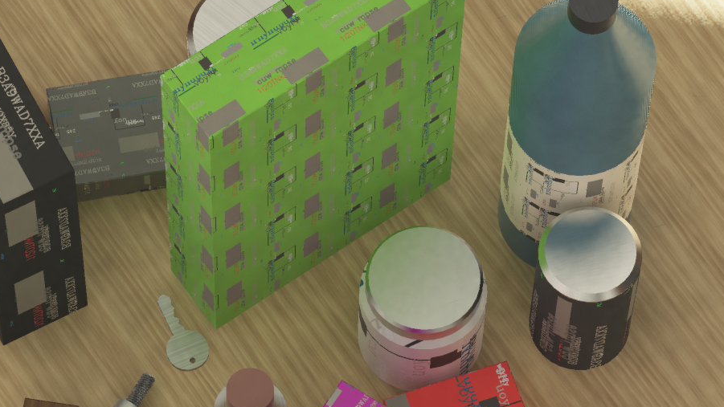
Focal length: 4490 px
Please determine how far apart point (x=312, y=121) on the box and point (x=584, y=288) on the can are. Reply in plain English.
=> They're about 0.7 ft apart.
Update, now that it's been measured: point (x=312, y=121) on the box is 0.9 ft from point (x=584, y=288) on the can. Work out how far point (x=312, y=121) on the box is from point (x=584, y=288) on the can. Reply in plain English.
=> From what you told me, 0.9 ft.
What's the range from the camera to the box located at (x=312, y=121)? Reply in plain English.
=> That's 11.7 ft.
